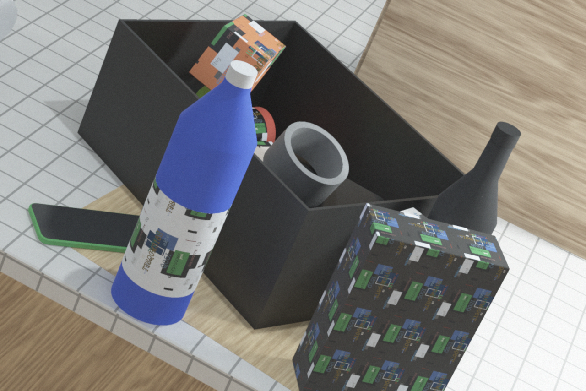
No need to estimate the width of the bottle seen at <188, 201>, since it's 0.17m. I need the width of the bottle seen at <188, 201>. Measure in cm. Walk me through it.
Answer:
Physical span = 17.0 cm (from the question)
So the width is 17.0 cm.
